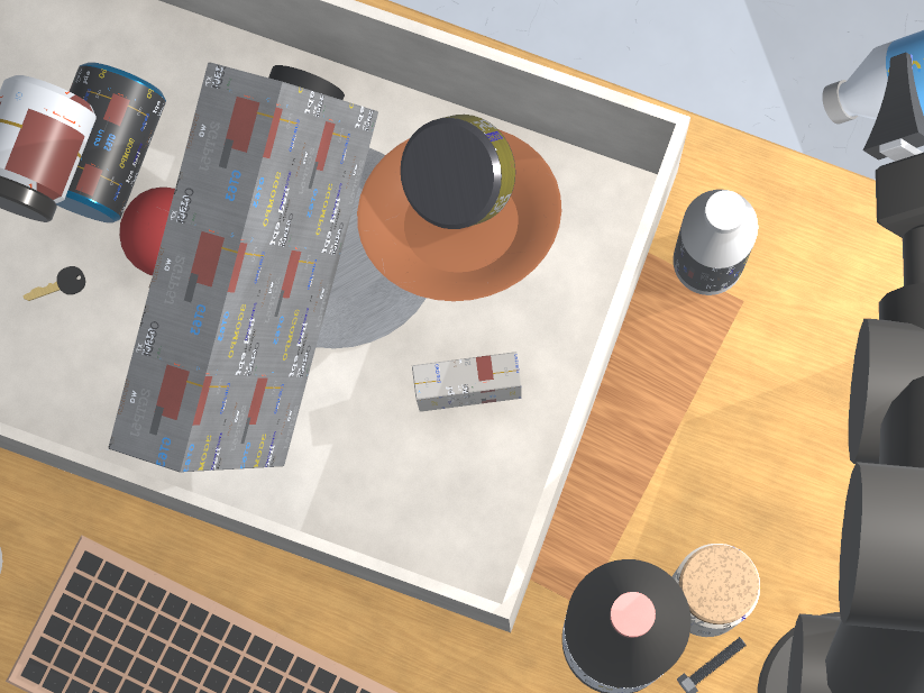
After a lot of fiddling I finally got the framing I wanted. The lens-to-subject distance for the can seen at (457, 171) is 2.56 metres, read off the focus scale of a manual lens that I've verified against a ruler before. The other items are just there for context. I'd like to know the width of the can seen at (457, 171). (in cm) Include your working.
Distance from the camera ≈ 256.0 cm (your figure)
Edges: (402, 185), (513, 157)
Apparent size = √((513 − 402)² + (185 − 157)²) = 114 px
Focal length ≈ 2500 px
Actual size = distance from the camera × apparent size / focal length = 256.0 × 114 / 2500 = 11.7 cm
